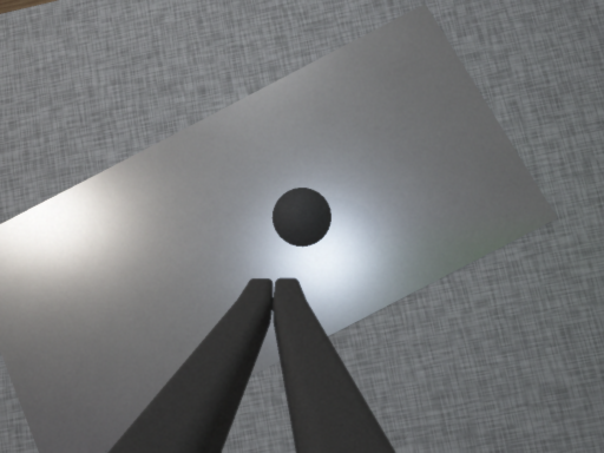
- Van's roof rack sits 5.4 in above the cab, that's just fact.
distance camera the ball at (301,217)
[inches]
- Maybe 13.8 in.
